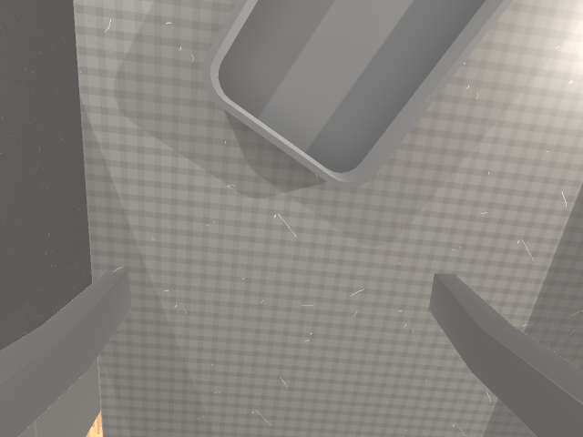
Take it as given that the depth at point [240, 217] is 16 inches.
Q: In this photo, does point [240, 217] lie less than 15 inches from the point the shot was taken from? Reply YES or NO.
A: NO
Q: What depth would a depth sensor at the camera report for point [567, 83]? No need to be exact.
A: about 15 inches
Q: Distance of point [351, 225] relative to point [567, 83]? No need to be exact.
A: about 10 inches
